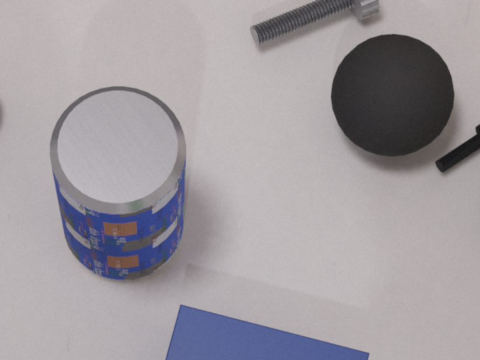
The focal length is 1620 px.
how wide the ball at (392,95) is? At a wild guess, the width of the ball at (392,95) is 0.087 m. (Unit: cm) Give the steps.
Distance ≈ 87.2 cm
Endpoints: (335, 74), (450, 115)
Span in the image = √((450 - 335)² + (115 - 74)²) = 122 px
Real span = distance · span in the image / focal length = 87.2 · 122 / 1620 = 6.6 cm
